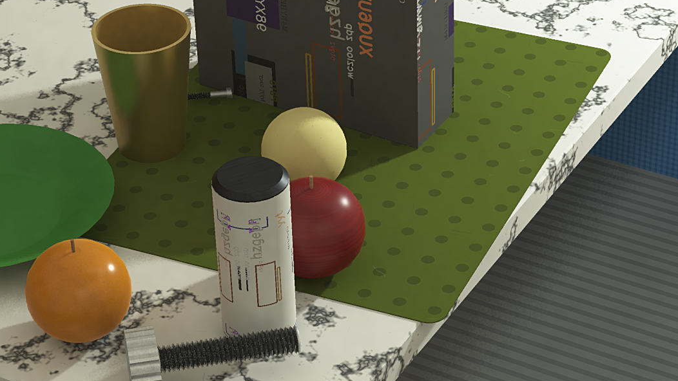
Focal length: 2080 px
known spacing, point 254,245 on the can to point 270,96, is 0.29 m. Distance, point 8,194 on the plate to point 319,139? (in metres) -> 0.22
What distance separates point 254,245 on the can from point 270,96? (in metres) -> 0.29
